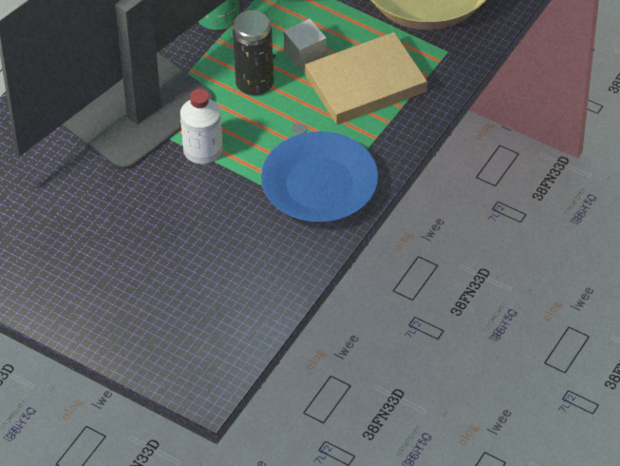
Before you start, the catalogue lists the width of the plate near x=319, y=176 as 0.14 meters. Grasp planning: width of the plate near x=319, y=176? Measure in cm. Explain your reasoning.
True size = 14.0 cm (your figure)
No estimate is needed, so the answer is 14.0 cm.
